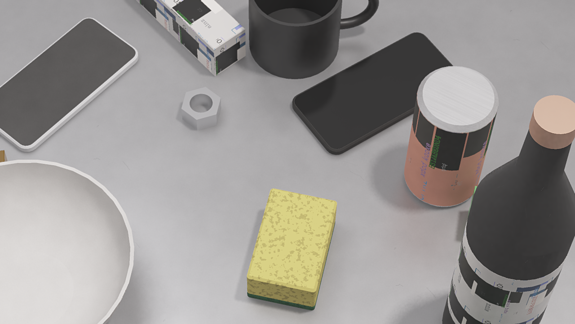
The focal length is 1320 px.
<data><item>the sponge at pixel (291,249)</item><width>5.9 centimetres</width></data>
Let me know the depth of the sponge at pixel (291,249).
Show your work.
Real span = 5.9 cm (from the question)
Edges: (256, 240), (326, 257)
Span in the image = √((326 - 256)² + (257 - 240)²) = 72 px
Distance from the camera = focal length × real span / span in the image = 1320 × 5.9 / 72 = 108.2 cm
